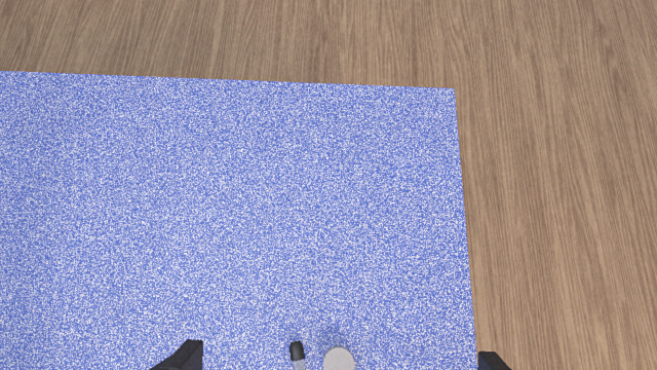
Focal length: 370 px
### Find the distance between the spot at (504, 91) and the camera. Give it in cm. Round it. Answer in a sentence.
Its depth is about 150 cm.

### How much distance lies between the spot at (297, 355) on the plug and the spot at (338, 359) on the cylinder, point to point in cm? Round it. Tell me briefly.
Around 5 cm, point to point.

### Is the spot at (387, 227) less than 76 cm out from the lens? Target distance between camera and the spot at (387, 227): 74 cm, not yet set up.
yes

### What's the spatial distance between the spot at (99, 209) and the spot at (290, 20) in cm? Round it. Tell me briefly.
Roughly 136 cm.

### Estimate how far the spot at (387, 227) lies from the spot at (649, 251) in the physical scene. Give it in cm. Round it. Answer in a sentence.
I get 133 cm.

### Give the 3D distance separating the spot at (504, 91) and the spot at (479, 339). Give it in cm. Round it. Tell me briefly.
About 96 cm apart.

